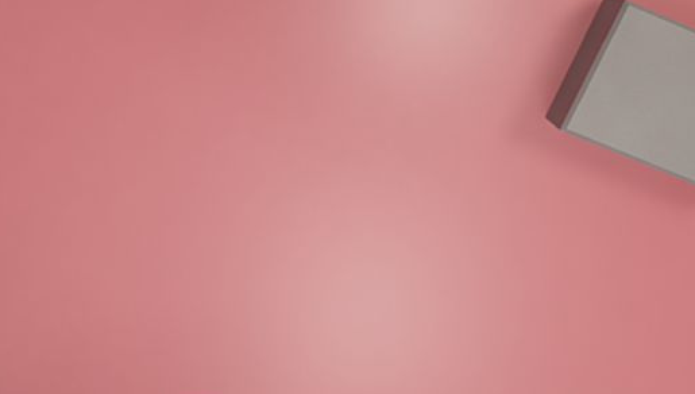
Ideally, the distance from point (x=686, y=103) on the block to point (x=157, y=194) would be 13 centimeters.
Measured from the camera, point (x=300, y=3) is 20.8 centimeters away.
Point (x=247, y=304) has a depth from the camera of 23.5 centimeters.
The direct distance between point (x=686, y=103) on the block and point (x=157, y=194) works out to 15.1 centimeters.
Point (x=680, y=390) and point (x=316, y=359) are 12 centimeters apart.
